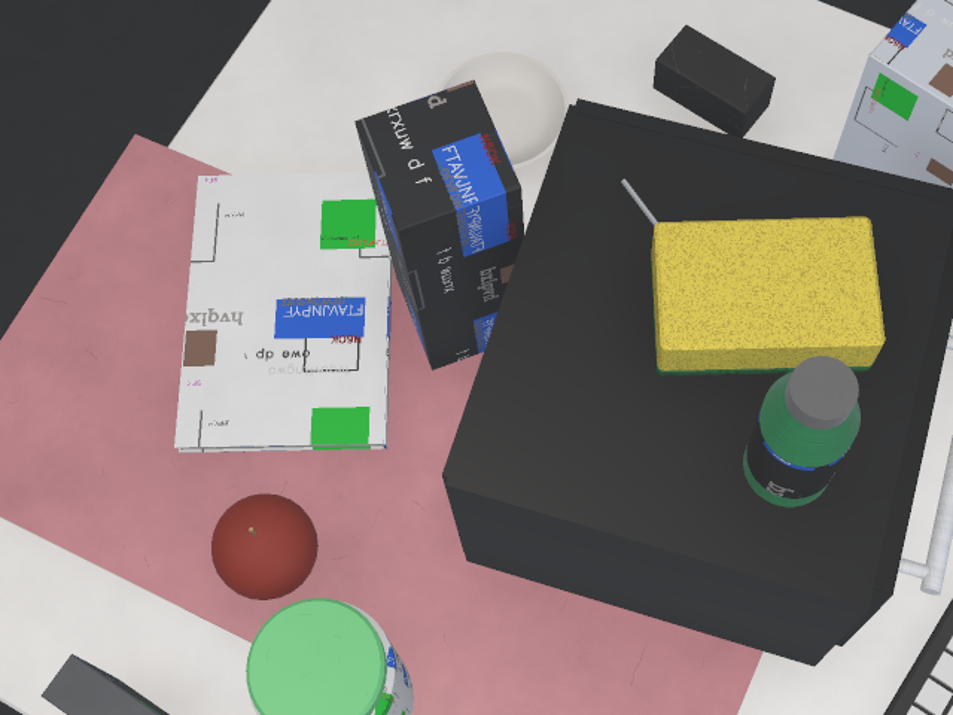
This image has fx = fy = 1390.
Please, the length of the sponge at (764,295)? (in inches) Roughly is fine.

5 in

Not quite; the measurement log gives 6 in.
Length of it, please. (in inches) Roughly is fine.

6 in

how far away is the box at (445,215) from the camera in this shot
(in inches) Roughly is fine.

38 in

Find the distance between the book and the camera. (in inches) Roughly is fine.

48 in

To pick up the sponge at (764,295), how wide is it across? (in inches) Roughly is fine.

4 in

